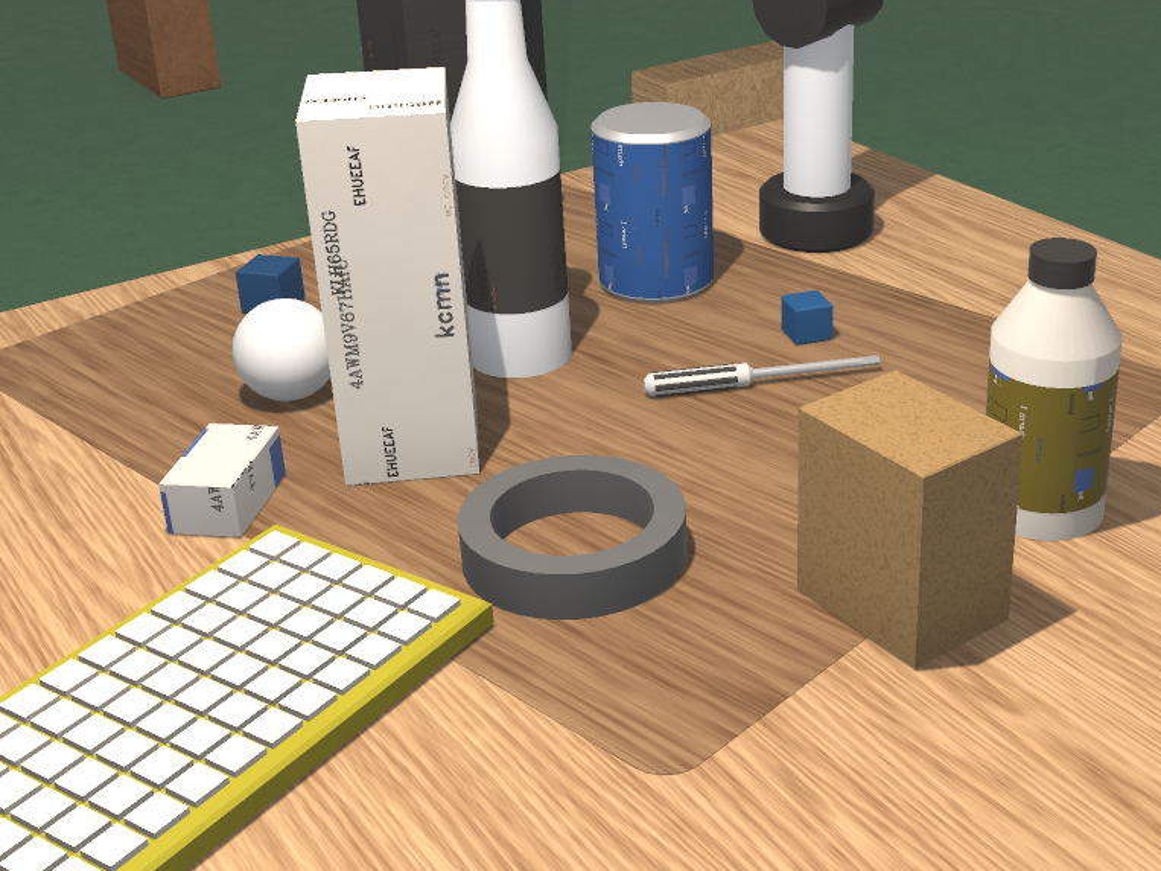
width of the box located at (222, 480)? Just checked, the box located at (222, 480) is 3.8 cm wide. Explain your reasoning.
Physical size = 3.8 cm (your figure)
Answer: 3.8 cm
